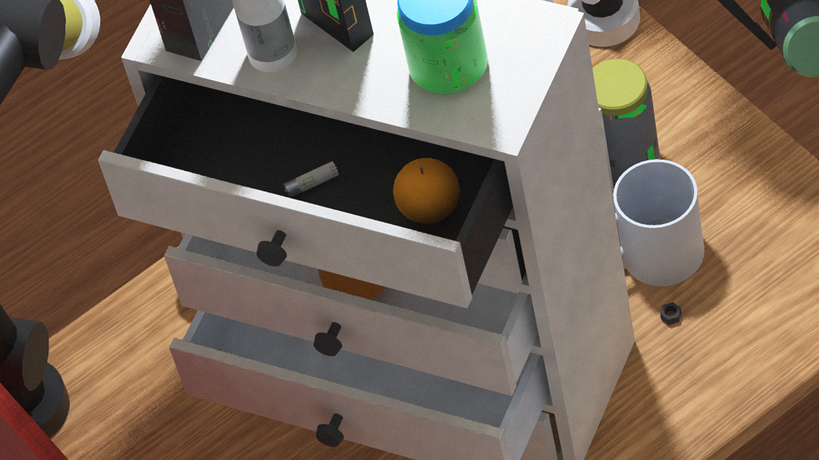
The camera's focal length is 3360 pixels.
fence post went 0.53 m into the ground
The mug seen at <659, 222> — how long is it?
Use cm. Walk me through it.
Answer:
Depth: about 345.9 cm
Edges: (651, 159), (666, 286)
Span in the image = sqrt((666 - 651)^2 + (286 - 159)^2) = 128 px
True span = depth * span in the image / focal length = 345.9 * 128 / 3360 = 13.2 cm
